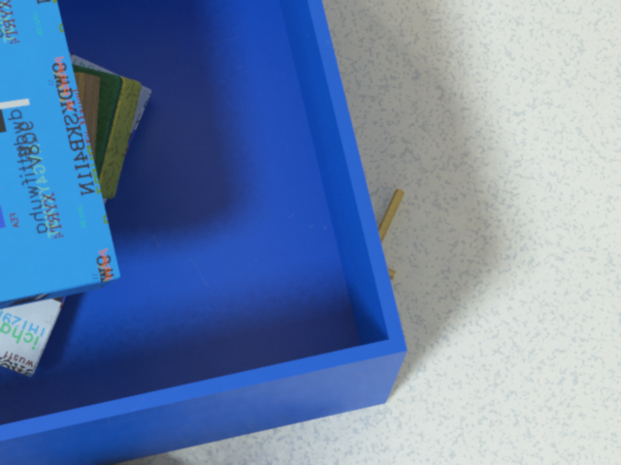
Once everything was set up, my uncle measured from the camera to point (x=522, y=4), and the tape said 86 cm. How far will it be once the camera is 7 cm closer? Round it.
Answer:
79 cm
